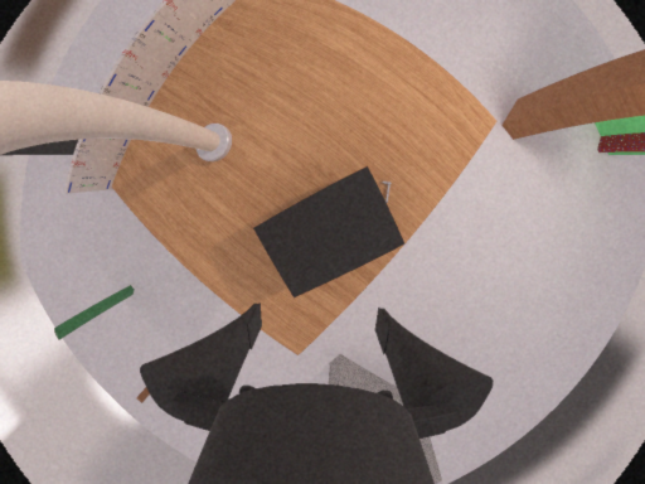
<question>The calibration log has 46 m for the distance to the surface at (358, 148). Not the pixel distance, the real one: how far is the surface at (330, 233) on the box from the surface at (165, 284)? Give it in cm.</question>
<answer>166.1 cm.</answer>
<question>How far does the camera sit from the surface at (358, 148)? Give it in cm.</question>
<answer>It looks closer to 46.2 cm, so I'd double-check that 46 m.</answer>
